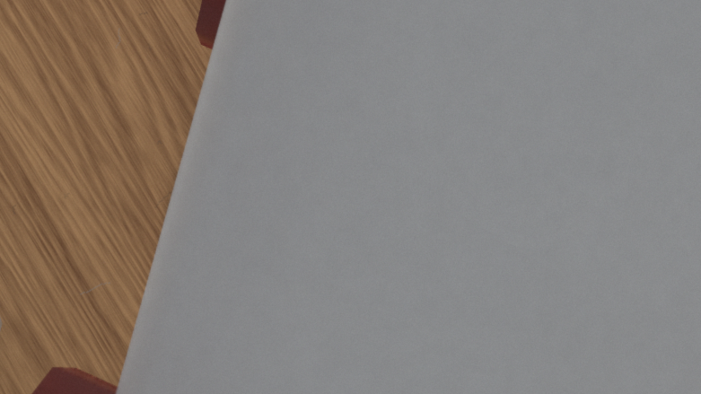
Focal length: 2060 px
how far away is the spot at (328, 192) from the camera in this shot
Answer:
About 0.182m
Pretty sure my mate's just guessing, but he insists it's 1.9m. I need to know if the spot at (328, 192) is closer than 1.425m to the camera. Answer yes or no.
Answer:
Yes
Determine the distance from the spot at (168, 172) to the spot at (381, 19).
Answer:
About 0.509m
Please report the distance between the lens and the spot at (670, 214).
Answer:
About 0.174m
